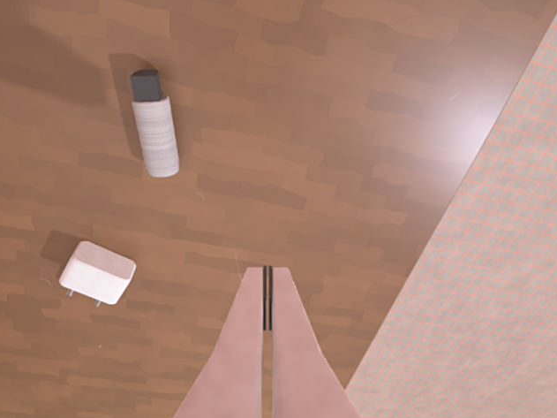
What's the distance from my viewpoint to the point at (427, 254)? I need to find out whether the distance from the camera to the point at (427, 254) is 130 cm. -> Approximately 133.8 cm.
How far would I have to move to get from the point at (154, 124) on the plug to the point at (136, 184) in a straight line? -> Approximately 5.2 cm.
